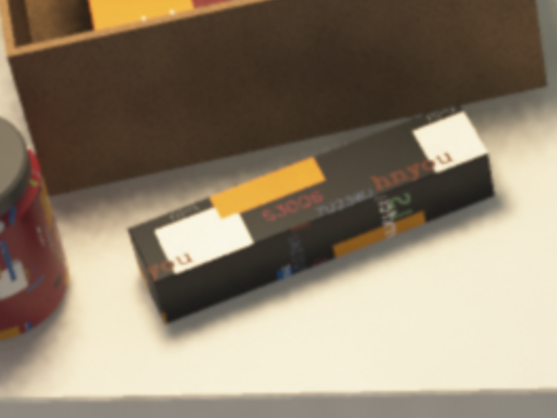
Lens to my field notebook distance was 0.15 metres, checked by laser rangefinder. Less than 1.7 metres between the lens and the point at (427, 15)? no
